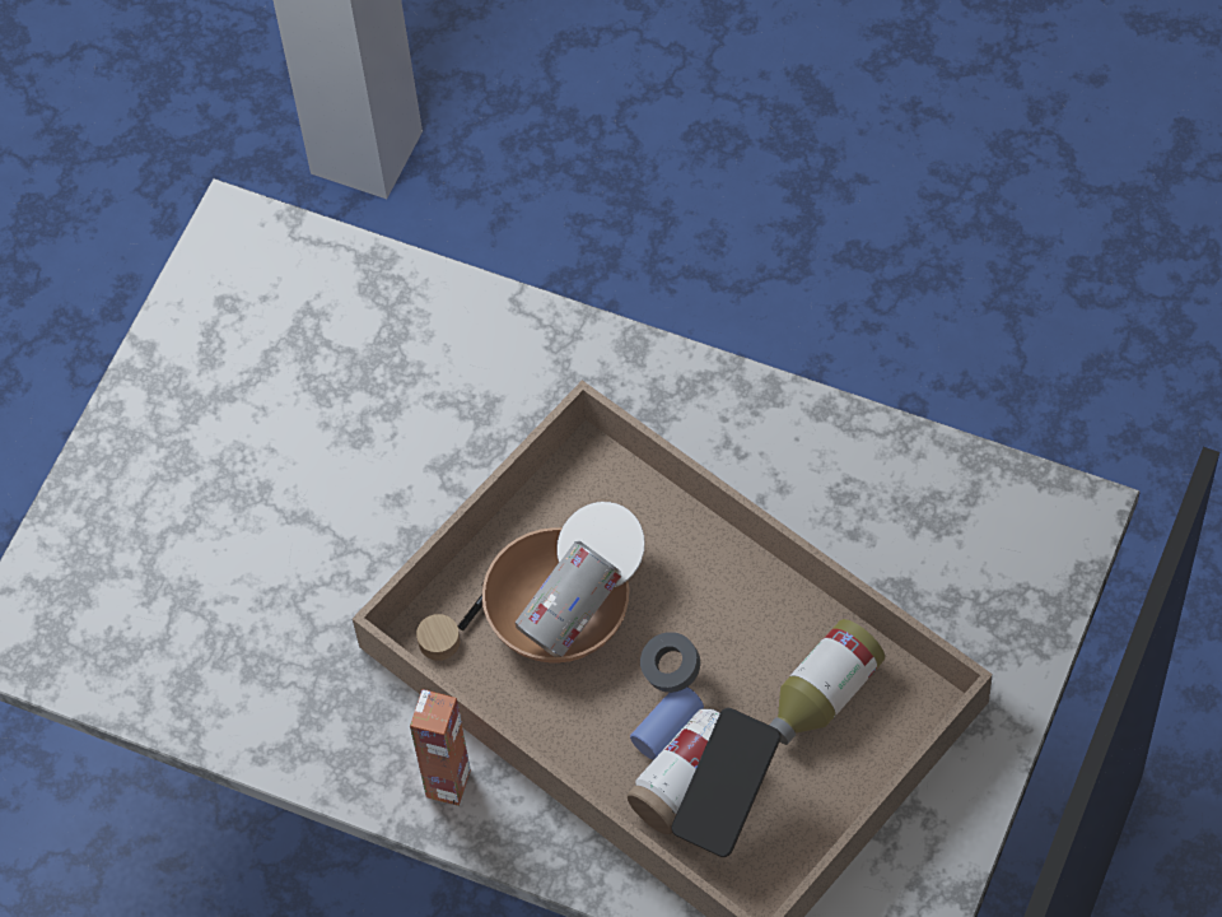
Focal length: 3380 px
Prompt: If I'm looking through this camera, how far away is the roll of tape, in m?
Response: 3.77m

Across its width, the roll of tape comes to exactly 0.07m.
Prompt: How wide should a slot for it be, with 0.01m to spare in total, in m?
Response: 0.08m

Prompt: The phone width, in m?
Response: 0.07m

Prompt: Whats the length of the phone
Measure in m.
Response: 0.15m

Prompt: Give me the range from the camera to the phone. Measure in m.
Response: 3.68m

